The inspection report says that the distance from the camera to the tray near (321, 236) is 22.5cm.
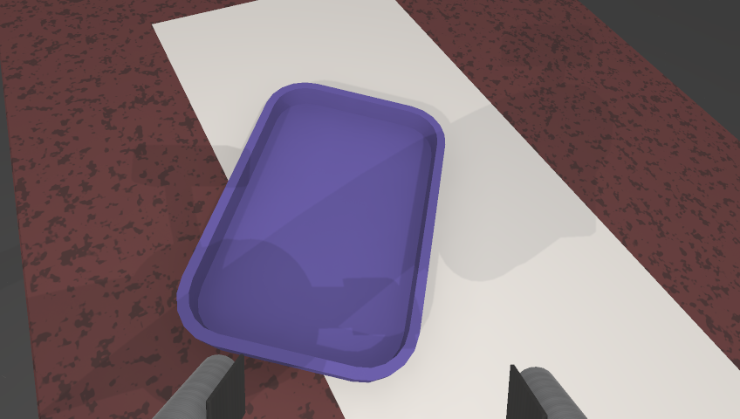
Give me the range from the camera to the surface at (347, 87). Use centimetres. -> 29.3
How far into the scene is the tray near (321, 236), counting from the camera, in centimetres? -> 22.5
